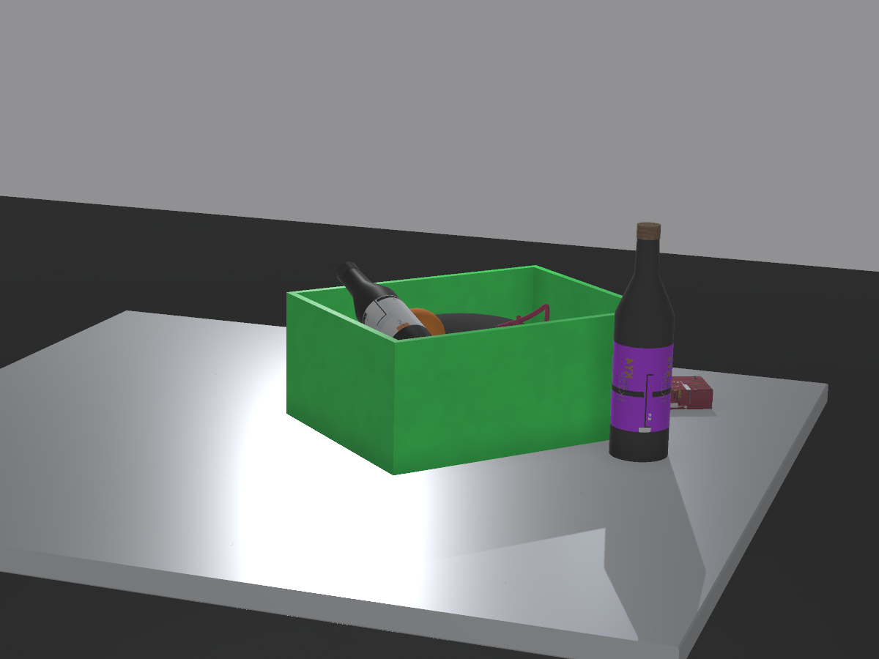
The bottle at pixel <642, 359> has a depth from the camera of 2.48m.
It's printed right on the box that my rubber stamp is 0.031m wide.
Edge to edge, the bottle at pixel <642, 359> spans 0.07m.
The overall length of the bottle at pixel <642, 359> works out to 0.31m.
